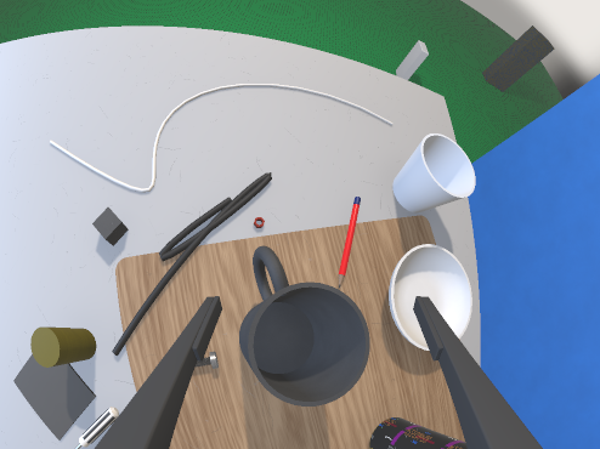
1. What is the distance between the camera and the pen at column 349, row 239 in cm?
The camera is separated from the pen at column 349, row 239 by 29.8 cm.
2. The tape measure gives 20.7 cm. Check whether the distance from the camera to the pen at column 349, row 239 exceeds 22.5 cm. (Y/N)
N
